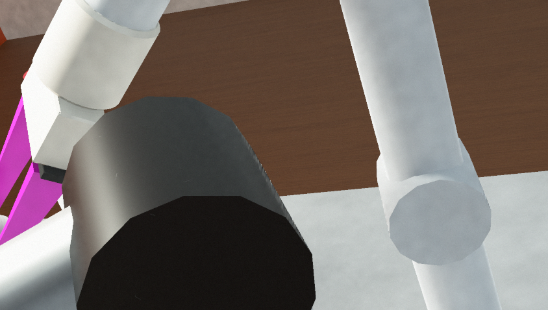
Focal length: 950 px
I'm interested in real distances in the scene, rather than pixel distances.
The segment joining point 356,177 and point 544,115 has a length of 57 cm.
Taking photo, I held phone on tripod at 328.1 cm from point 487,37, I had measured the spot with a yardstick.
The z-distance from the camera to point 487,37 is 328.1 cm.
